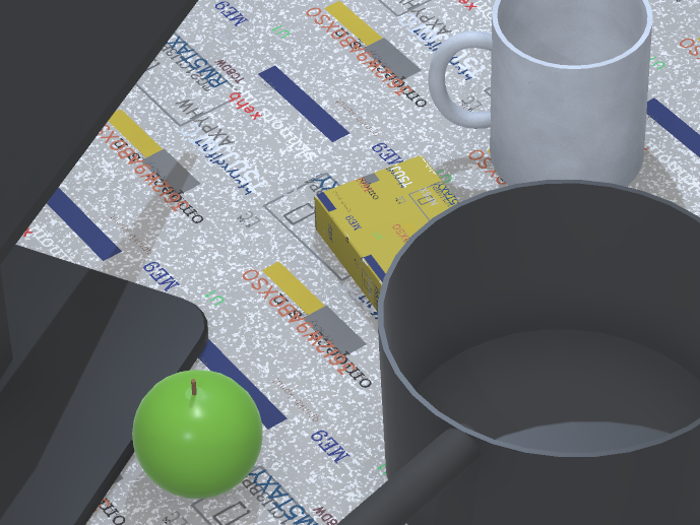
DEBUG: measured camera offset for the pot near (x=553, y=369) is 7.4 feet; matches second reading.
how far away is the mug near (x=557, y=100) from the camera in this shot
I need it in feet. 7.6 feet
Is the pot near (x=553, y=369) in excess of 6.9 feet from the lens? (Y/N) Y
